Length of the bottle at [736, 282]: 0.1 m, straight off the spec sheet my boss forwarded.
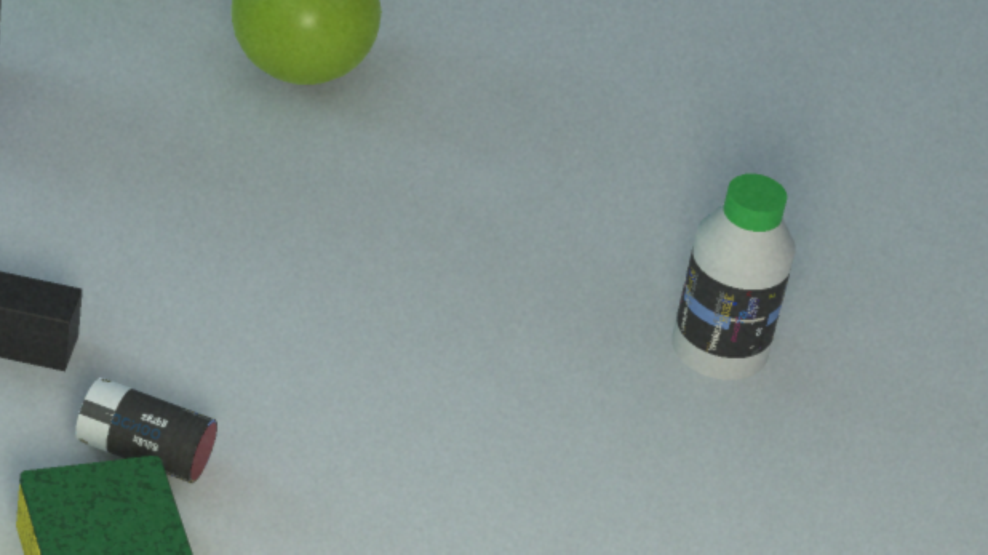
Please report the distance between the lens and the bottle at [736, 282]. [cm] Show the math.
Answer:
Real size = 10.0 cm, as given
Edges: (712, 377), (762, 175)
Size in the image = √((762 - 712)² + (377 - 175)²) = 208 px
Focal length ≈ 3510 px
Depth = focal length × real size / size in the image = 3510 × 10.0 / 208 = 168.8 cm
